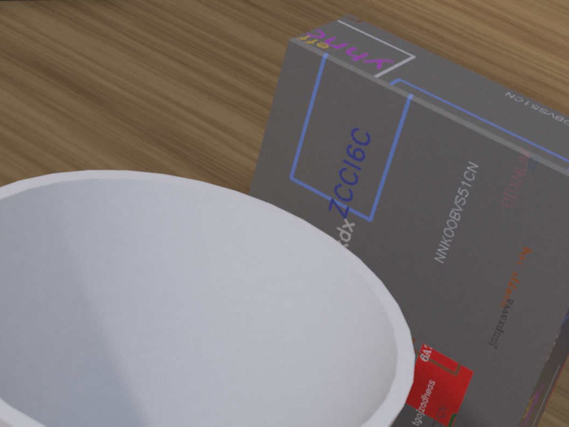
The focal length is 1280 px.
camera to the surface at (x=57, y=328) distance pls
0.252 m
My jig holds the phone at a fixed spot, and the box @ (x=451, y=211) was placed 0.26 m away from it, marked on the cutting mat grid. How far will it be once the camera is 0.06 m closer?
0.2 m
